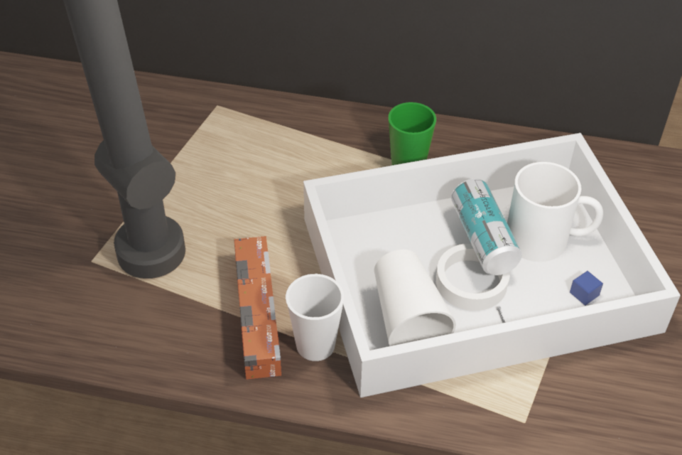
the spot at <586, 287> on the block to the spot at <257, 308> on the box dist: 0.42 meters
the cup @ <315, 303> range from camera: 1.24 meters
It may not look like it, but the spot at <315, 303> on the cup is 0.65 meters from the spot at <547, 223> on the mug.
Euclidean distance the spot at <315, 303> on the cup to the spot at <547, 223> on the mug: 0.65 meters
